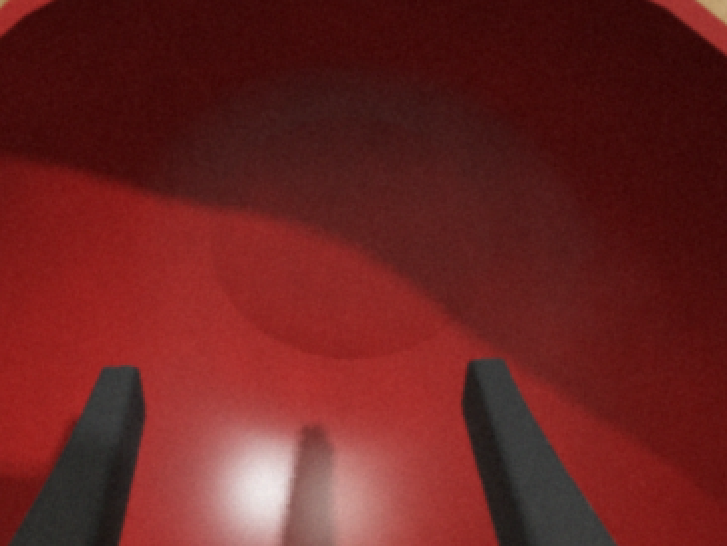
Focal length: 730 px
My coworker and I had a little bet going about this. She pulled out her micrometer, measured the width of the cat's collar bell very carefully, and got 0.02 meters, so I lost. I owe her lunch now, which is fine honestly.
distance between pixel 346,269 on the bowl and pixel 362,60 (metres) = 0.06
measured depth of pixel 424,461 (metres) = 0.22
